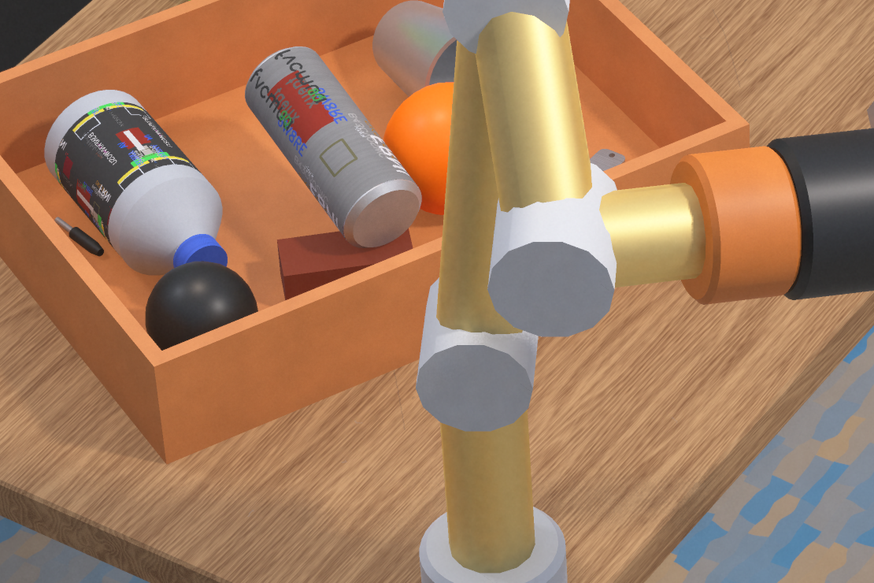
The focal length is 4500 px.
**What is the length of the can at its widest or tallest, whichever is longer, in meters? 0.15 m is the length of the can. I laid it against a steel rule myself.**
0.15 m.

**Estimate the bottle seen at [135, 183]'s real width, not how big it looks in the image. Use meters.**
0.07 m

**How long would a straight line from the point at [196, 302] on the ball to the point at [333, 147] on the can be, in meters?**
It comes to 0.15 m.

